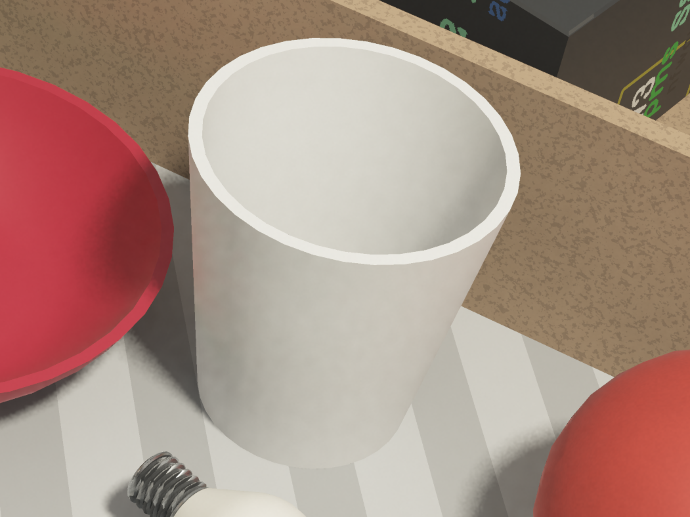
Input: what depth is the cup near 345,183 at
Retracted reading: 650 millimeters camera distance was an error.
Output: 516 millimeters.
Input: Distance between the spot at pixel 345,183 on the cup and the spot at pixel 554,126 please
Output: 52 millimeters.
